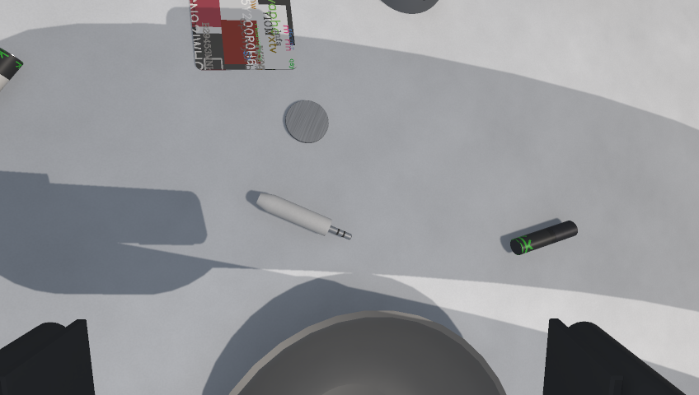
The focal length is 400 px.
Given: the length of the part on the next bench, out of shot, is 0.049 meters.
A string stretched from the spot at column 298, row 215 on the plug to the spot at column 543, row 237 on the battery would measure 0.151 meters.
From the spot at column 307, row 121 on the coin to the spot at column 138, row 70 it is 0.089 meters.
